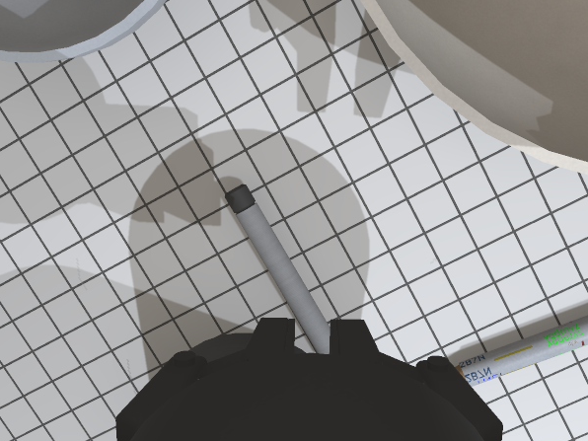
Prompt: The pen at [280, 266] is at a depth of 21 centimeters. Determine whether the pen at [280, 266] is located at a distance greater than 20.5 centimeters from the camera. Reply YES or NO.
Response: YES

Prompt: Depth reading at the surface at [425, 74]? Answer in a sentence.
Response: That's 13.3 centimeters.

